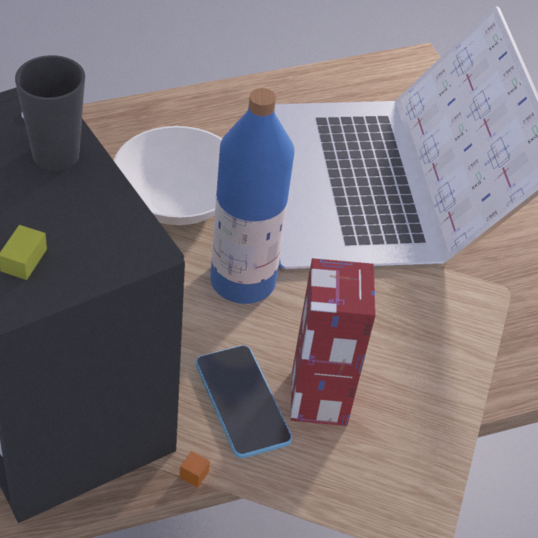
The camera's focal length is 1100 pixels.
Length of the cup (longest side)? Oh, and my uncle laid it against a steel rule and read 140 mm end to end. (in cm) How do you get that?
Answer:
Actual size ≈ 14.0 cm (your figure)
Answer: 14.0 cm
